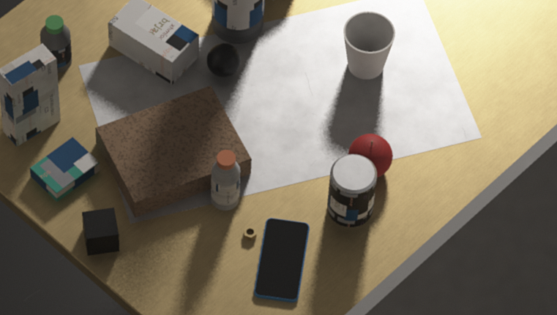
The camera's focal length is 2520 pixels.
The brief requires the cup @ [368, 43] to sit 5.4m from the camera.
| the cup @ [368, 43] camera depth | 4.23m. |
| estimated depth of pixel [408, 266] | 3.6m. |
